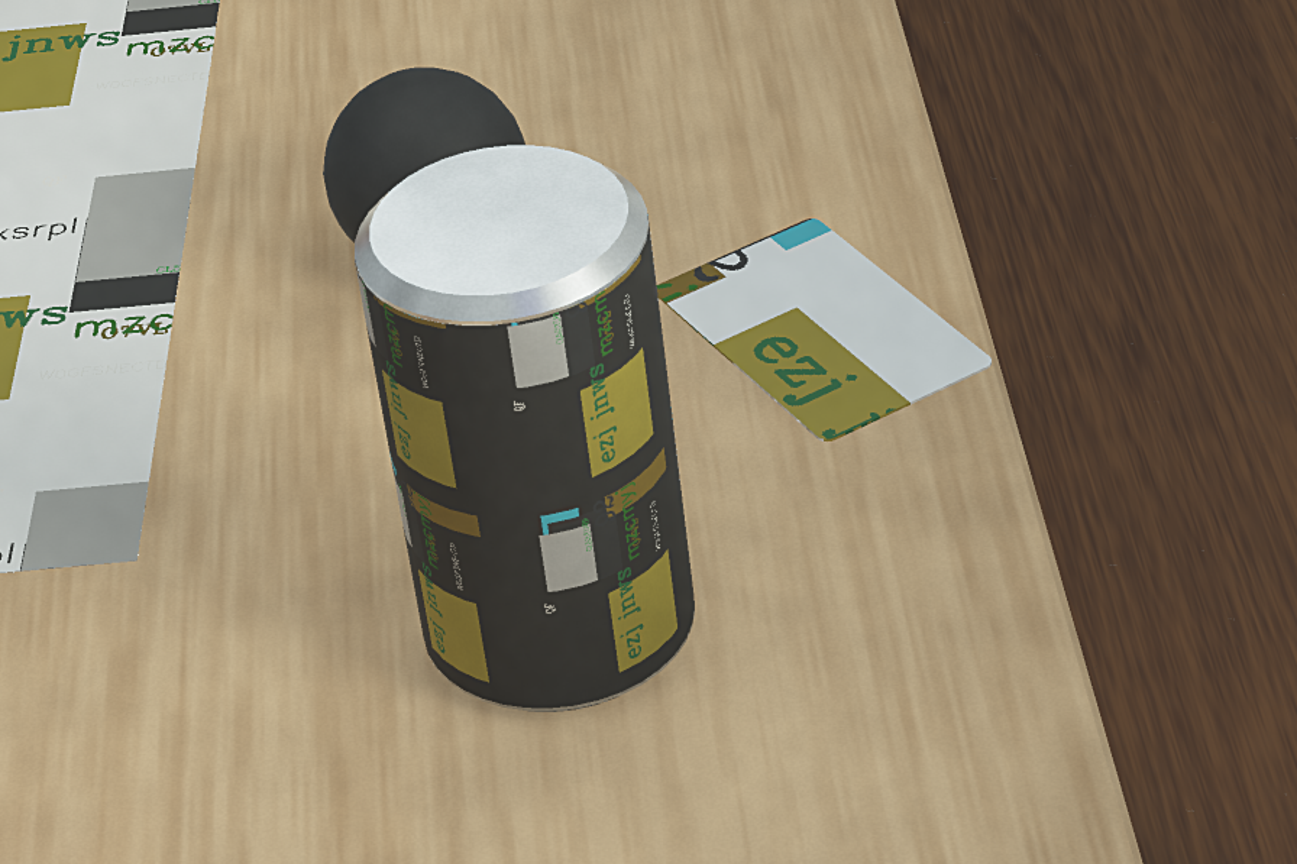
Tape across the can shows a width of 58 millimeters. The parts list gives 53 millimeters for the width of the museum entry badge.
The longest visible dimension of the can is 120 millimeters.
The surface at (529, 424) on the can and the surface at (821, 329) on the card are 164 millimeters apart.
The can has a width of 58 millimeters.
